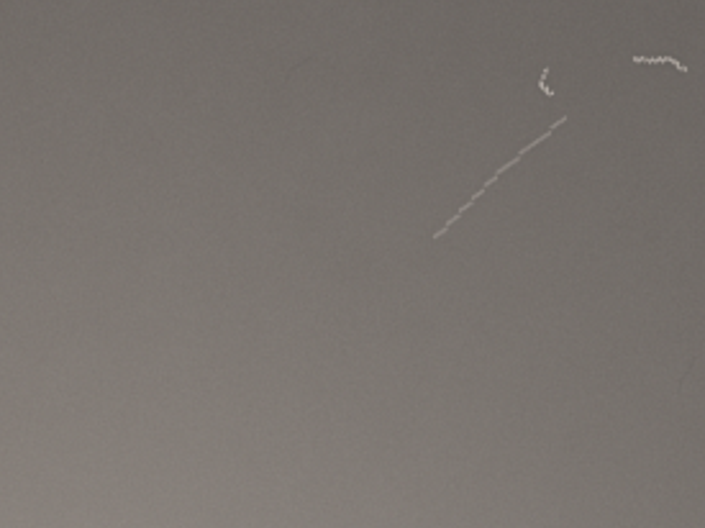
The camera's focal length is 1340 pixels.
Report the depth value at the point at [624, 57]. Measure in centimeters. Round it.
21

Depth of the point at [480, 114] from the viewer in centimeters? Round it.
20

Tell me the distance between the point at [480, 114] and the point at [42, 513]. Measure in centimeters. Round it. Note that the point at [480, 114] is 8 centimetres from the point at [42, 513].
8

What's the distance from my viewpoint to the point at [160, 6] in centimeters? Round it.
15

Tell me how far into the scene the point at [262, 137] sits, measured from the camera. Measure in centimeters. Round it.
17

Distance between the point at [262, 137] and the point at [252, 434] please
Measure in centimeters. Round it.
4

